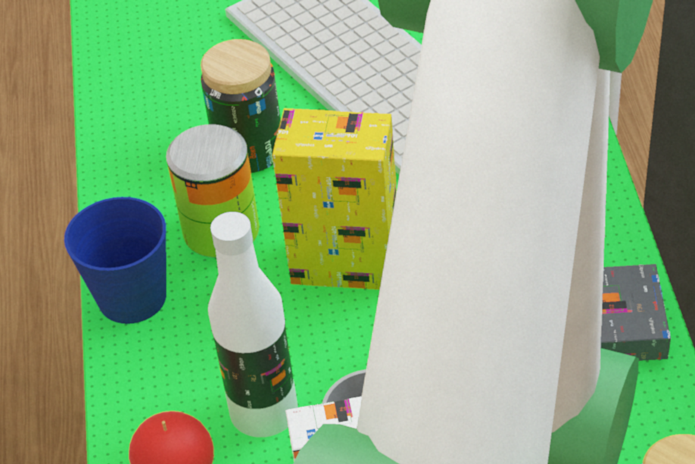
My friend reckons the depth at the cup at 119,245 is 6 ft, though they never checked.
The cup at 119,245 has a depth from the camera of 5 ft.
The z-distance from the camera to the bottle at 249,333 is 4 ft.
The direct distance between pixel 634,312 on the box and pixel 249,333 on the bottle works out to 1 ft.
